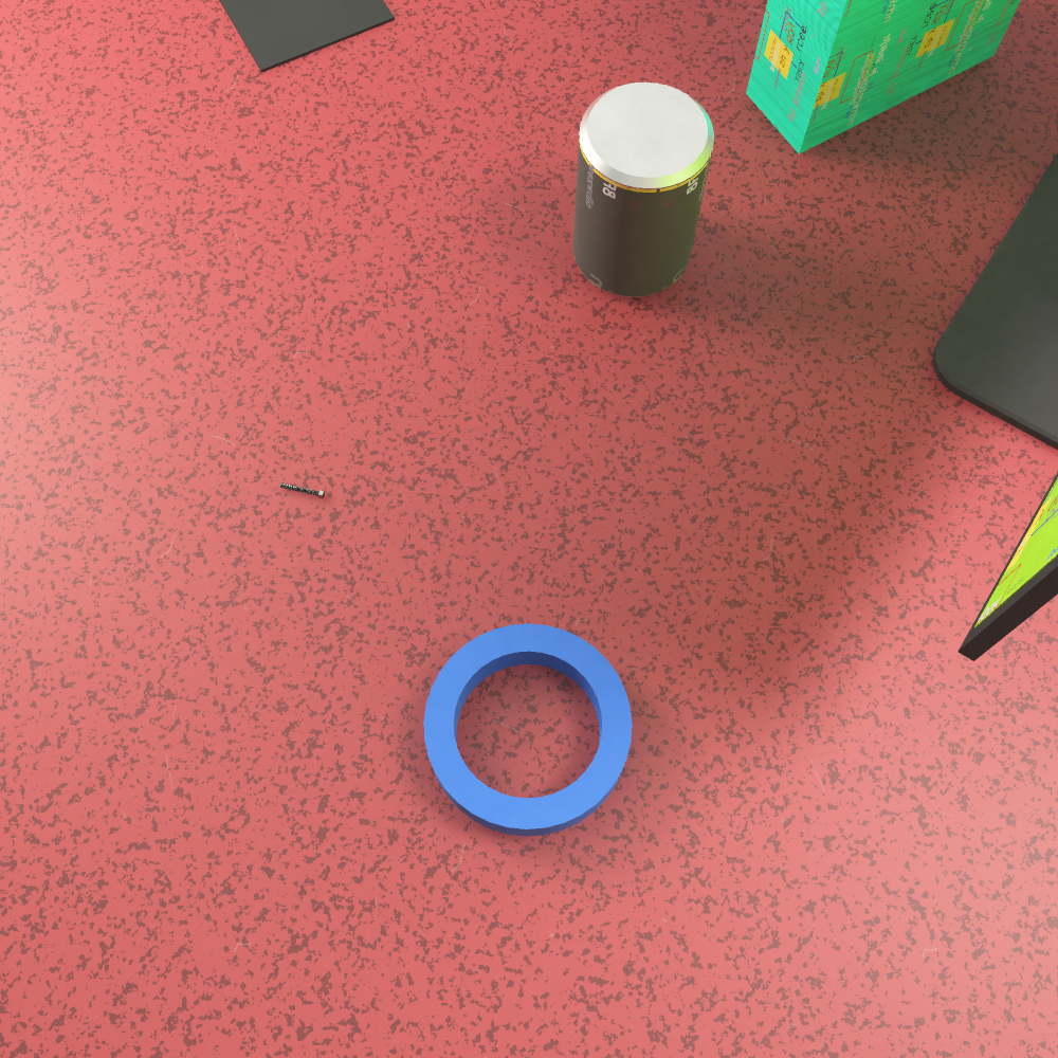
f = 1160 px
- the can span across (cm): 7
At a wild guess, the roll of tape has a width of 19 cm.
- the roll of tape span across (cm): 11
